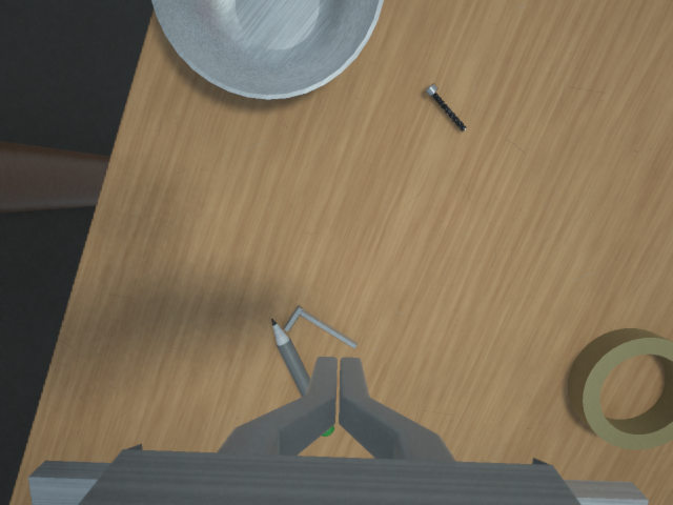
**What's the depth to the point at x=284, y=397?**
Looks like 38.2 cm.

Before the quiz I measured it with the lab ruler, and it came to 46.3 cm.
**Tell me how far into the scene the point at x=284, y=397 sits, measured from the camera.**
46.3 cm.

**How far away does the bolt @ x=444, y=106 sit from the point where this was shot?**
It's 40.3 cm away.

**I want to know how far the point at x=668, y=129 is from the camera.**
41.4 cm.

